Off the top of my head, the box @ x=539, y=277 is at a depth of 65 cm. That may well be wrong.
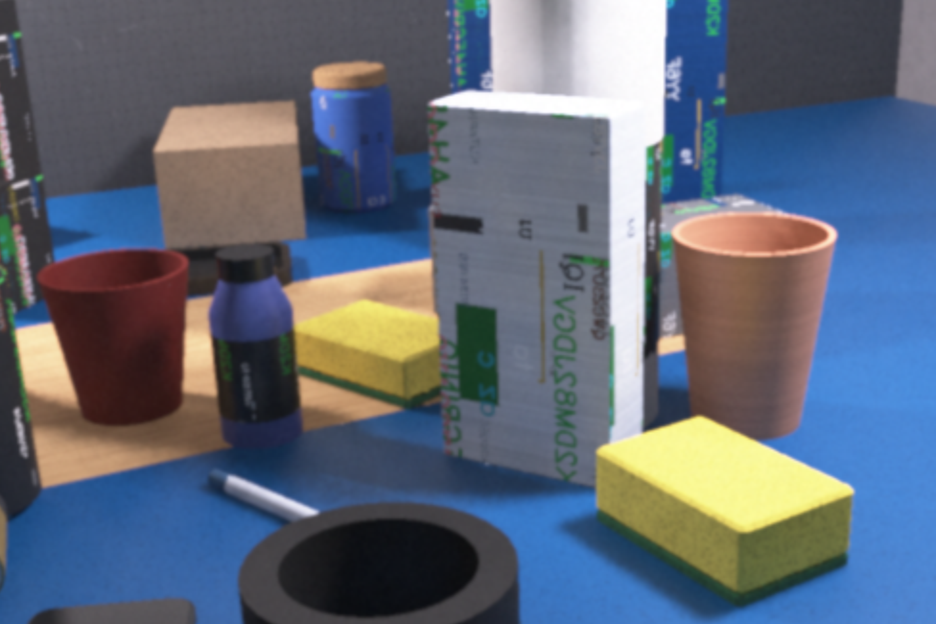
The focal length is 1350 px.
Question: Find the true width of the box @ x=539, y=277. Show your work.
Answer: Distance: about 66.4 cm
Edges: (438, 288), (643, 291)
Size in pixels = sqrt((643 - 438)^2 + (291 - 288)^2) = 205 px
Actual size = distance * size in pixels / focal length = 66.4 * 205 / 1350 = 10.1 cm
